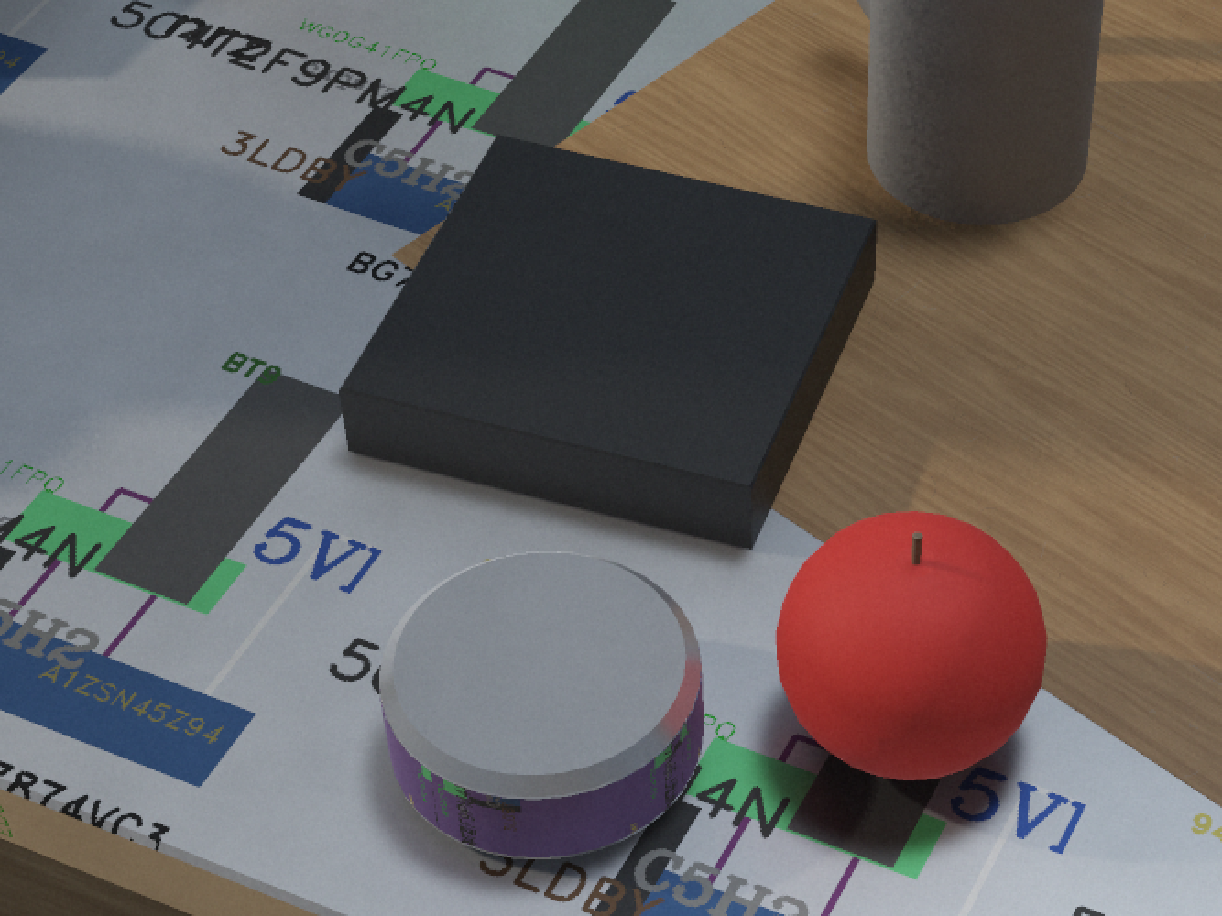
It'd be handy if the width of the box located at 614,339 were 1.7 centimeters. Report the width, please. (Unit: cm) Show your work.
Distance: about 85.3 cm
Opposite edges: (405, 284), (825, 387)
Span in pixels = sqrt((825 - 405)^2 + (387 - 284)^2) = 432 px
Focal length: about 2830 px
Actual span = distance * span in pixels / focal length = 85.3 * 432 / 2830 = 13.0 cm
